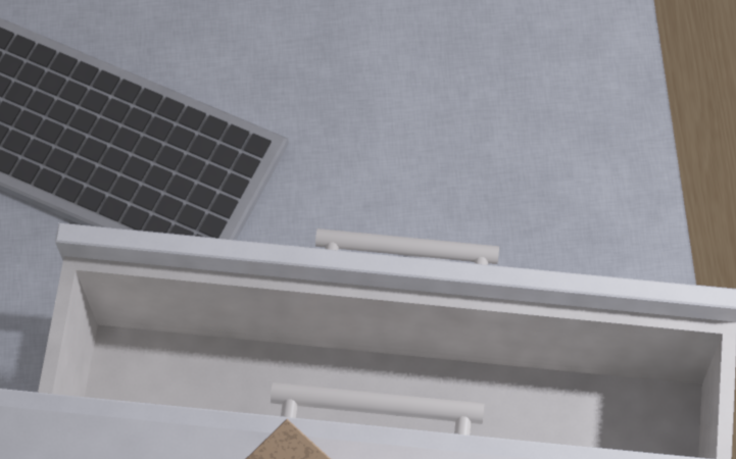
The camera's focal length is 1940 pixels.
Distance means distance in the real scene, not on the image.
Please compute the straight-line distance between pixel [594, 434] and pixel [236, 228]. 41.8 cm.
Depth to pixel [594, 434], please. 117.5 cm.
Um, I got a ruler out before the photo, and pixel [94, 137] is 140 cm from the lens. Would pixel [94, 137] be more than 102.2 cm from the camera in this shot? Yep.
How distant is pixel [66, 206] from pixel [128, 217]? 4.5 cm.
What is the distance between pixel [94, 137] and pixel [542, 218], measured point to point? 32.5 cm.
